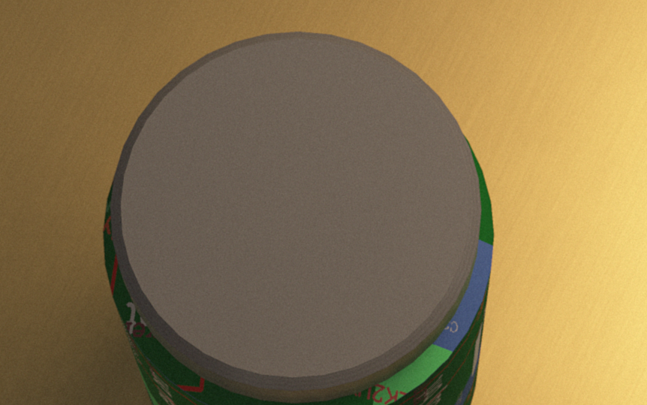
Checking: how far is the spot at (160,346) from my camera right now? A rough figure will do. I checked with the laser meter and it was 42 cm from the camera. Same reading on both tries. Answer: Based on your figure, 42 cm.
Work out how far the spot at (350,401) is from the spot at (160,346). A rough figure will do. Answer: Straight line: 3 cm.
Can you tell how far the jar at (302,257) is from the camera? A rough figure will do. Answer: That's 41 cm.
